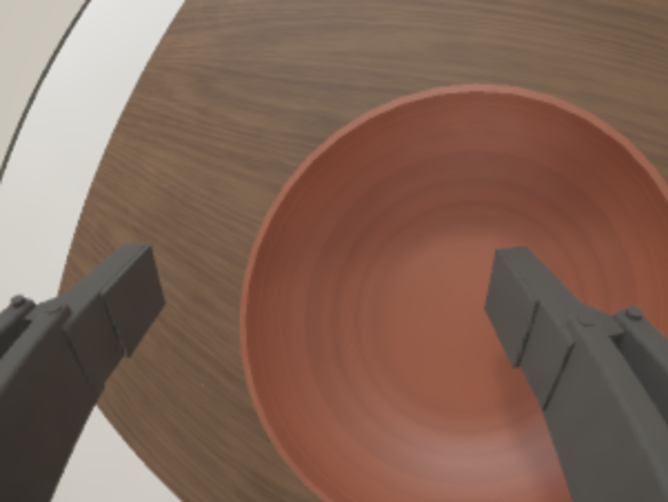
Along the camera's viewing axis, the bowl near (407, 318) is 148mm out.
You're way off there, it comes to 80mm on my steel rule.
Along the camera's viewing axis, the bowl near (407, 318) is 80mm out.
